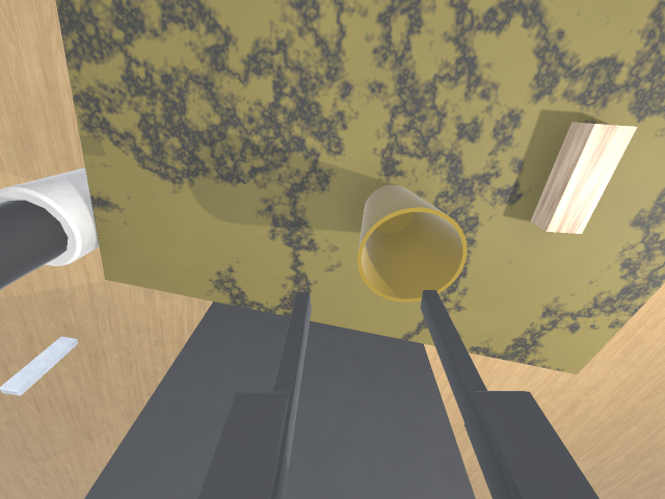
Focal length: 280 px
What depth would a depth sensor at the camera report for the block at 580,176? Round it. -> Its depth is about 0.24m.
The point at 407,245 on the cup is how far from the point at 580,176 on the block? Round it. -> Straight line: 0.16m.
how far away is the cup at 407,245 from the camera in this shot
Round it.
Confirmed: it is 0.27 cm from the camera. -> 0.27 cm can't be right. It looks like about 0.27m.
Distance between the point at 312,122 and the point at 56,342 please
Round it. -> Looks like 1.66m.
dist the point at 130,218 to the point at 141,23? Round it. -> Looks like 0.18m.
